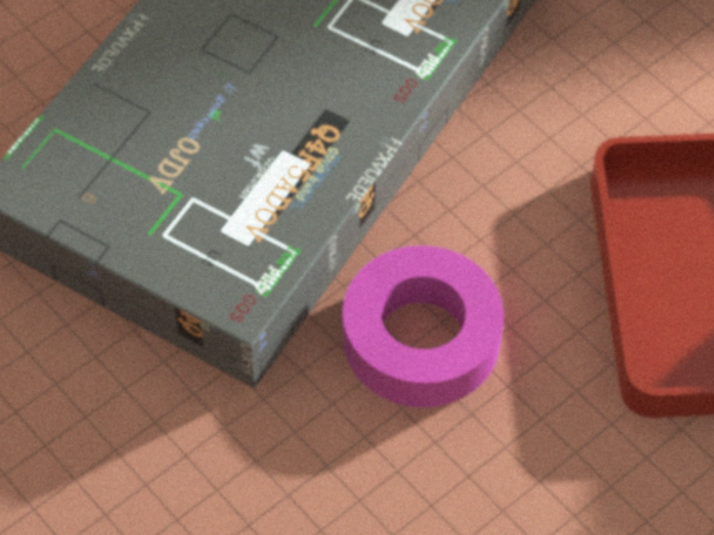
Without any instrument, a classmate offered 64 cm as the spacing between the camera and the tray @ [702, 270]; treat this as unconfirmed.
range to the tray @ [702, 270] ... 77 cm
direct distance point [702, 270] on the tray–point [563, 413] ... 8 cm
